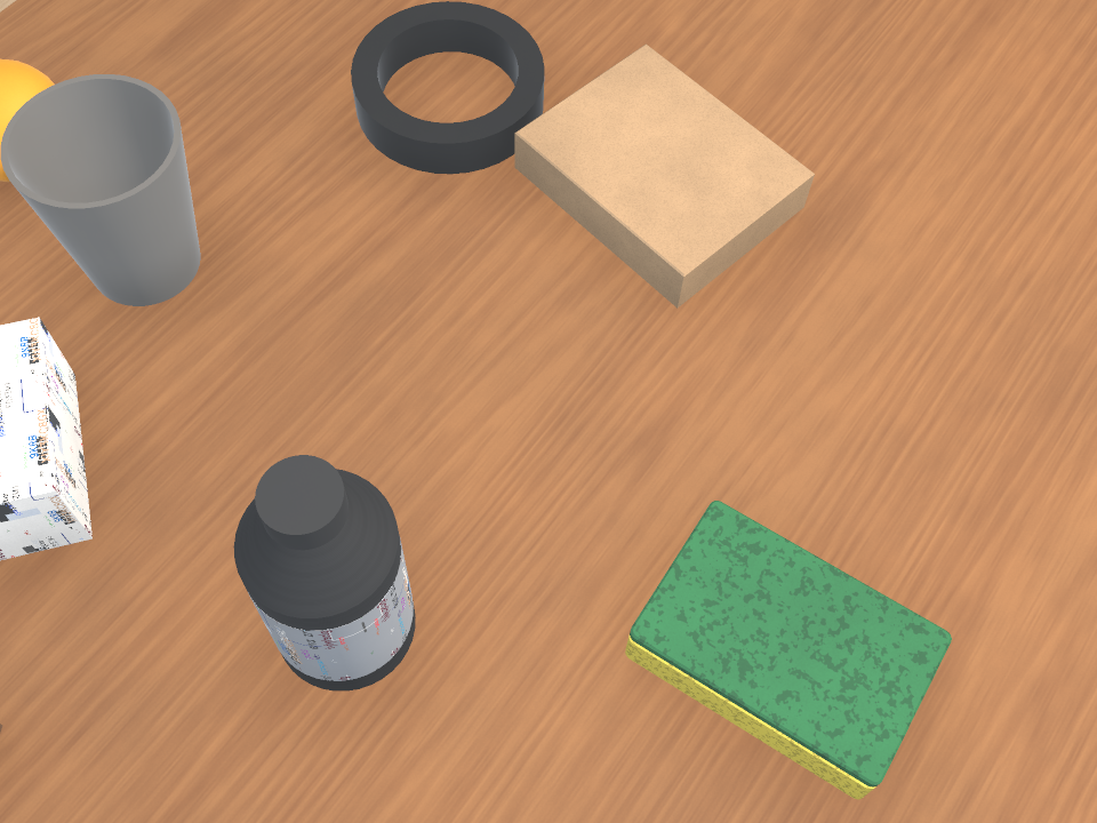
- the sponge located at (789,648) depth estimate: 492 mm
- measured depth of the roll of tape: 680 mm
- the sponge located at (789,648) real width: 78 mm
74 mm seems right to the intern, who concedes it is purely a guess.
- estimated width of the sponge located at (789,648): 78 mm
